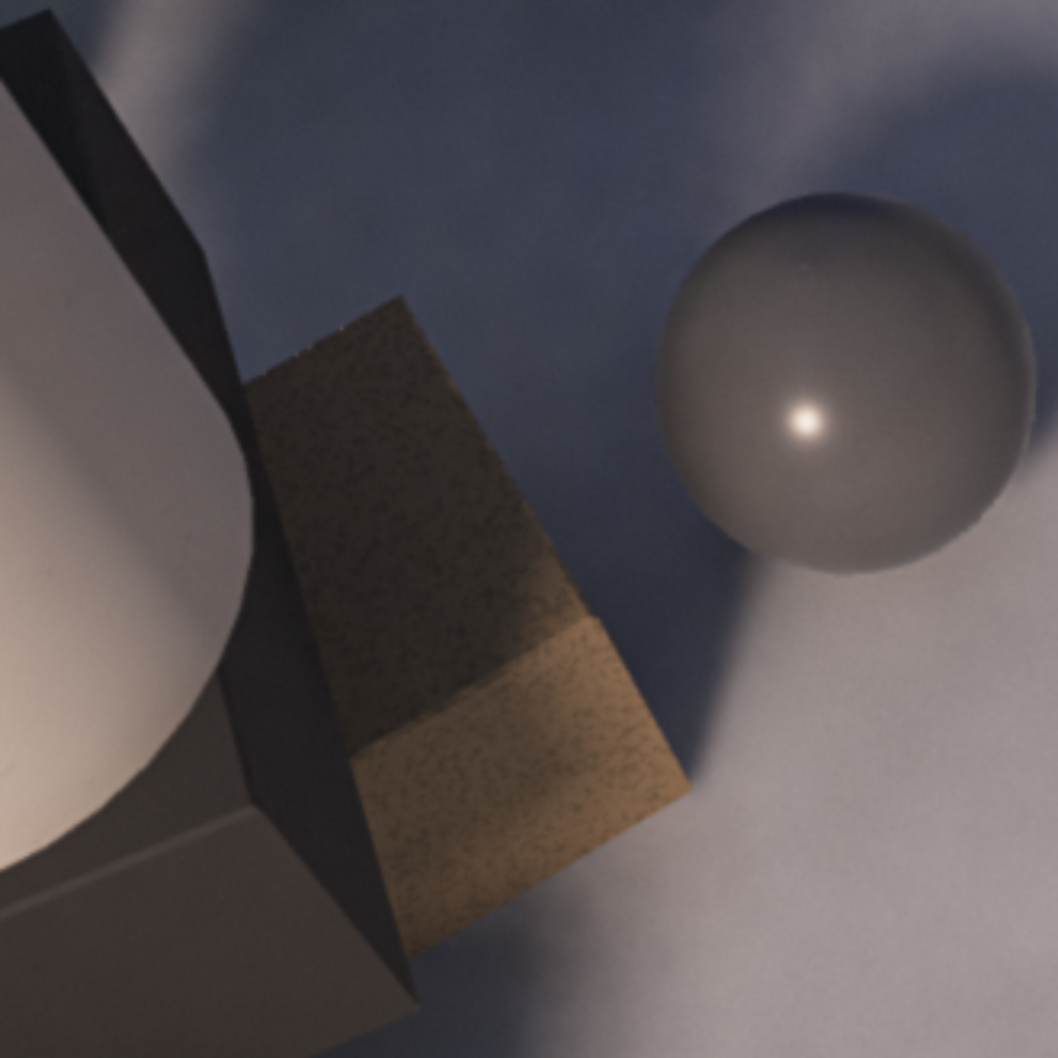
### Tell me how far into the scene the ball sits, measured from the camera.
456 millimetres.

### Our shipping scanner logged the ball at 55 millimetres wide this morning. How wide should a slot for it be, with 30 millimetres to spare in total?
85 millimetres.

